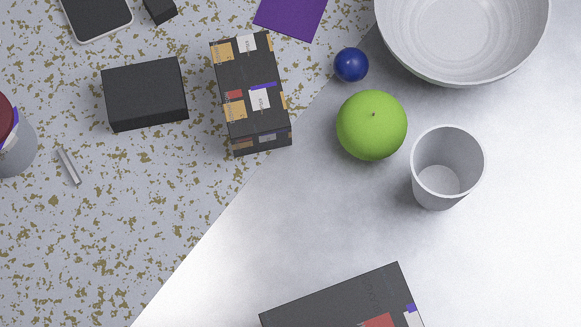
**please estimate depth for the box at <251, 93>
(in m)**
1.27

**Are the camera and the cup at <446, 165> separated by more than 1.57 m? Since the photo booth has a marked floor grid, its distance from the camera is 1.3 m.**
no

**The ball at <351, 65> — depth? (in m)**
1.3

